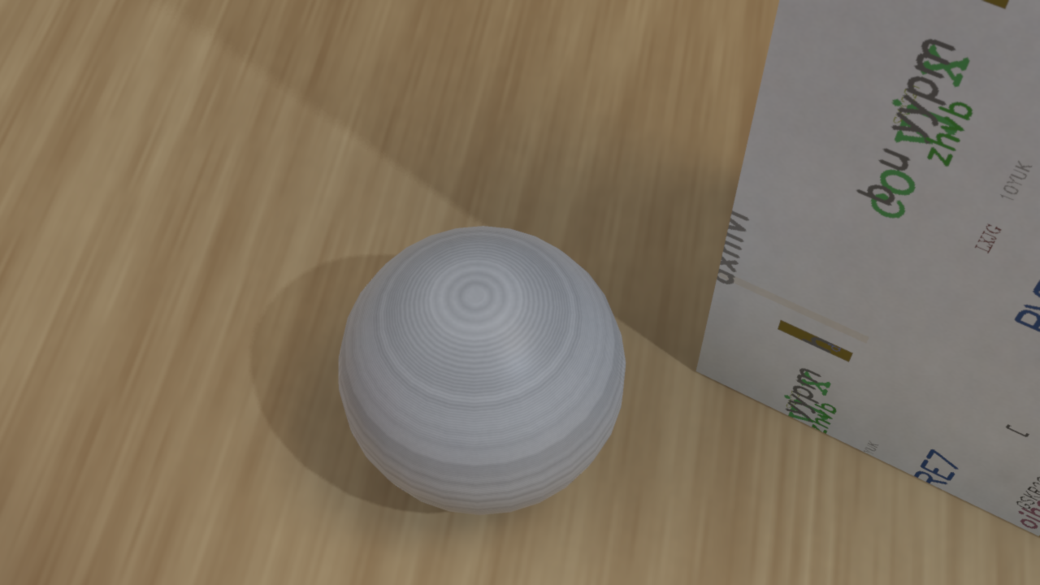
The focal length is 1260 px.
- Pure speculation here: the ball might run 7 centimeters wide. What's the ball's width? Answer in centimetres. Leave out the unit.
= 5.4
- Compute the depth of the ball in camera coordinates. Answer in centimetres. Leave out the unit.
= 22.2
